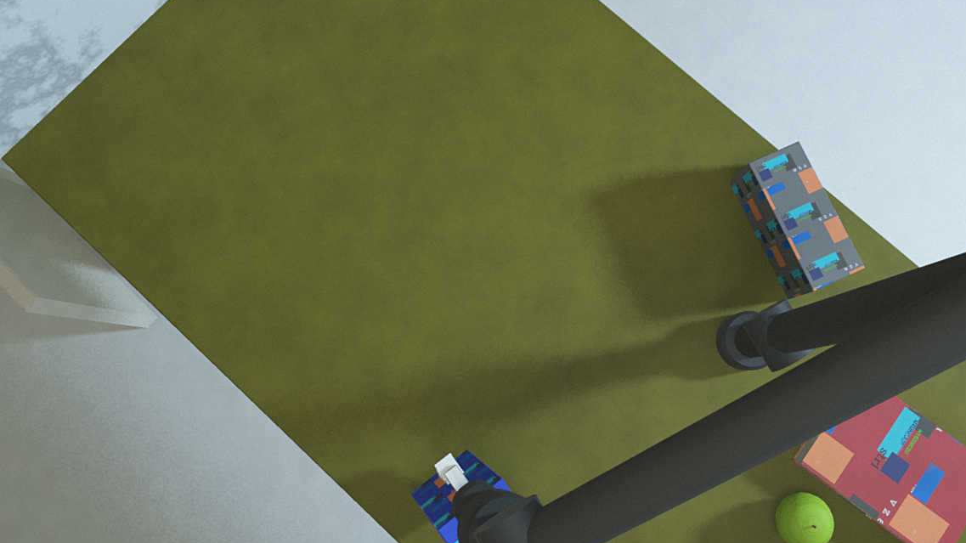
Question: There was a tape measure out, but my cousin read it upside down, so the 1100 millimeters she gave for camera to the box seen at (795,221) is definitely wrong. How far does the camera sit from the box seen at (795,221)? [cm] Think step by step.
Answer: Real size ~ 9.4 cm
Opposite edges: (759, 239), (830, 203)
Size in the image = sqrt((830 - 759)**2 + (239 - 203)**2) = 80 px
Focal length ~ 780 px
Distance = focal length * real size / size in the image = 780 * 9.4 / 80 = 91.7 cm
